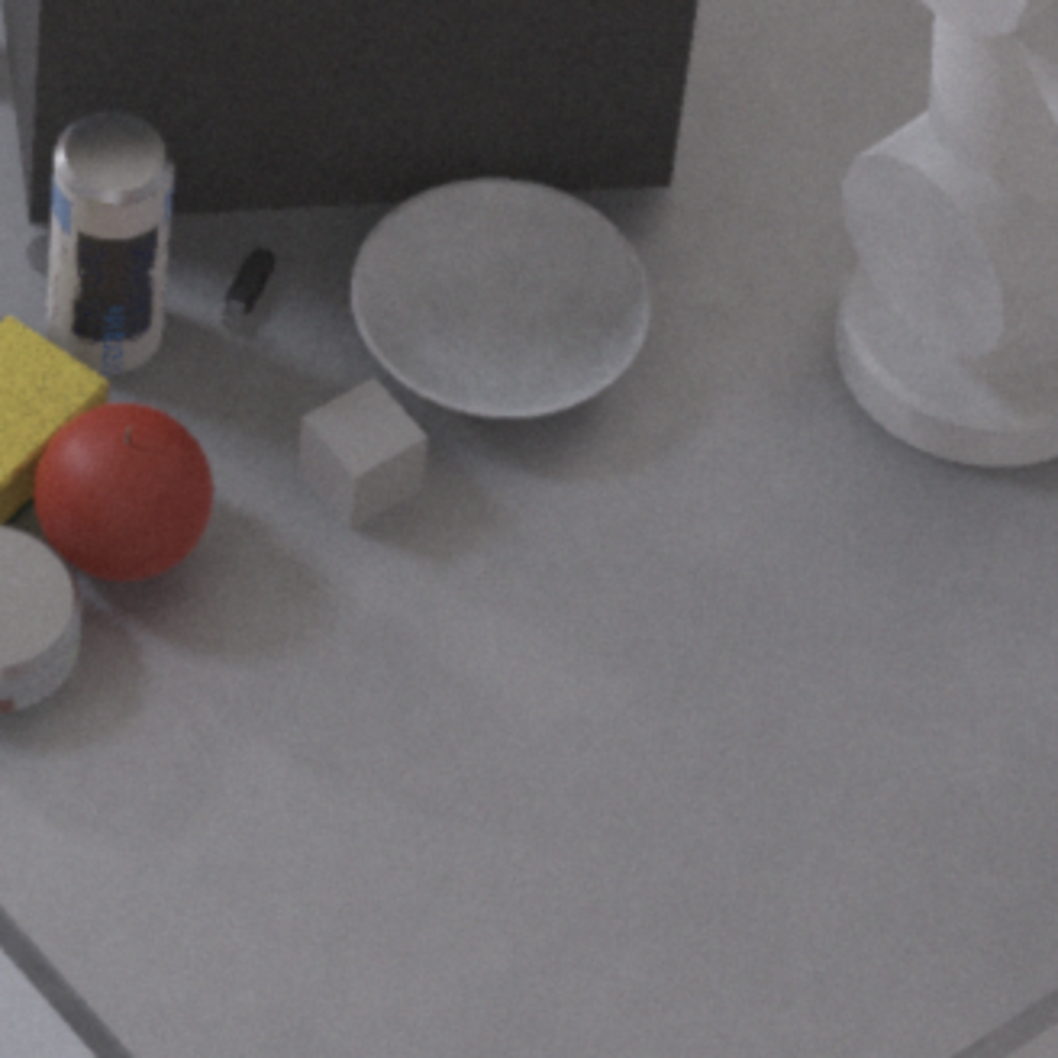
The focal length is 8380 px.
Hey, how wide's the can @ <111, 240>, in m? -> 0.05
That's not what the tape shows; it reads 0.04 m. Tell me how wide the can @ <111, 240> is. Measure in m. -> 0.04
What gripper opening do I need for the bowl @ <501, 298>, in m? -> 0.11
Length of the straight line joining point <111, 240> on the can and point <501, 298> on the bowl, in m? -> 0.17
